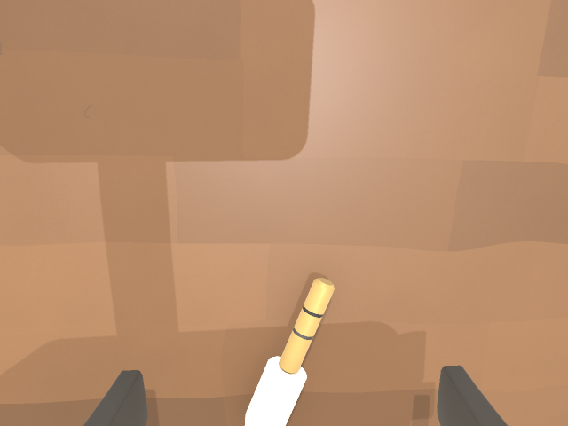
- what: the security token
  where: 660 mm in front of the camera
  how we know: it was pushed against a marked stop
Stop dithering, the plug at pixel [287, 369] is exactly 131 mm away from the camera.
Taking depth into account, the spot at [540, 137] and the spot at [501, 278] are 40 mm apart.
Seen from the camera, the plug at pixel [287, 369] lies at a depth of 131 mm.
